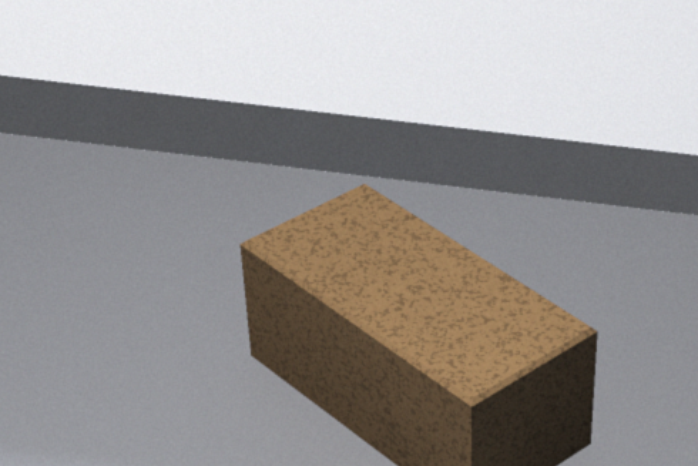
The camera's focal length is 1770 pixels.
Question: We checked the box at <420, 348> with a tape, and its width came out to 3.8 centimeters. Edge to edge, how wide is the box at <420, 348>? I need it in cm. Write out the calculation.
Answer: True span = 3.8 cm, as given
No estimate is needed, so the answer is 3.8 cm.
